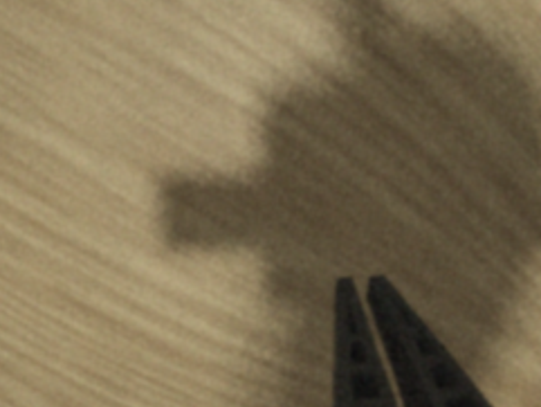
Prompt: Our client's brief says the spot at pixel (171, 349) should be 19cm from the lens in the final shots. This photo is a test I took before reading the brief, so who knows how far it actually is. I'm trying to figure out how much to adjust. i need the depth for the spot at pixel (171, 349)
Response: 14.6cm

